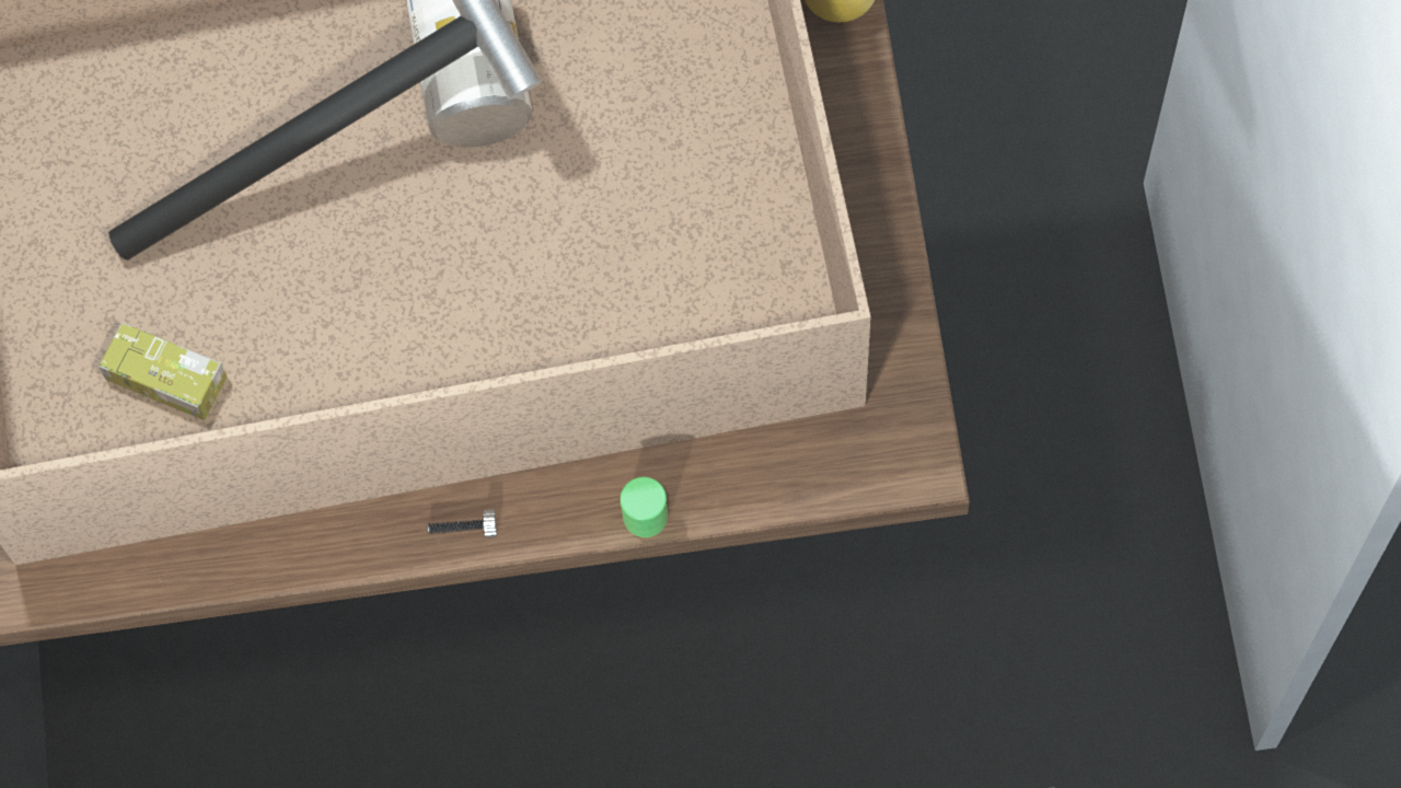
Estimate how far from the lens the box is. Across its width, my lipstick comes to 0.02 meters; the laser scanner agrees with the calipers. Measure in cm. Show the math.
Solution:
True size ≈ 4.1 cm
Opposite edges: (151, 397), (174, 344)
Size in the image = √((174 − 151)² + (397 − 344)²) = 58 px
Focal length ≈ 3390 px
Distance = focal length × true size / size in the image = 3390 × 4.1 / 58 = 239.6 cm
